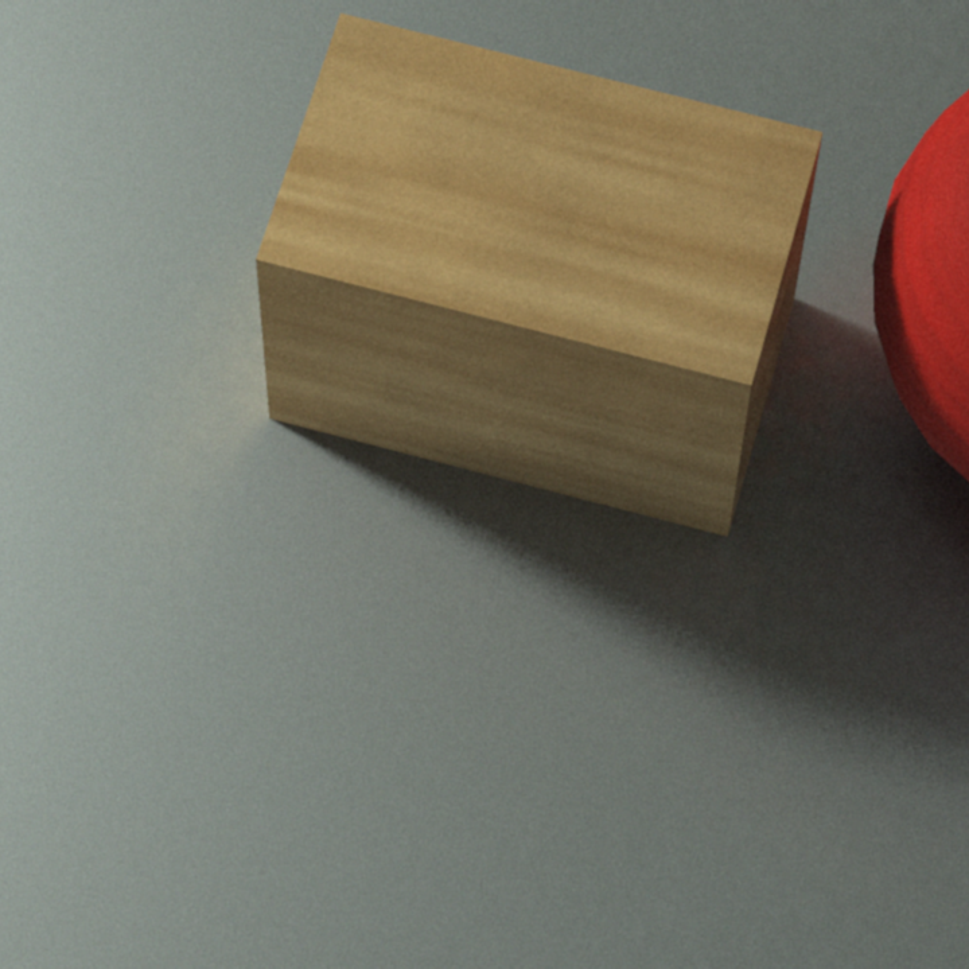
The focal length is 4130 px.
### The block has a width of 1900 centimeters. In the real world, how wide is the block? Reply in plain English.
That 1900 centimeters doesn't fit this picture. I'd estimate 8.4 centimeters.

